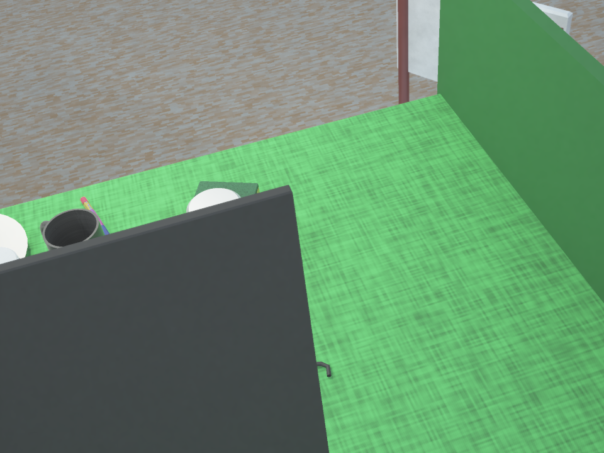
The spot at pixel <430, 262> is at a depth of 102.8 centimeters.
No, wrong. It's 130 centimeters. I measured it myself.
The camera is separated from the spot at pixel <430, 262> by 130 centimeters.
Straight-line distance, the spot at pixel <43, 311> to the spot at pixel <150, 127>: 315 centimeters.
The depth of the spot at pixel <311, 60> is 391 centimeters.
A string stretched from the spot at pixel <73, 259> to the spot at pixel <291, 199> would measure 16.4 centimeters.
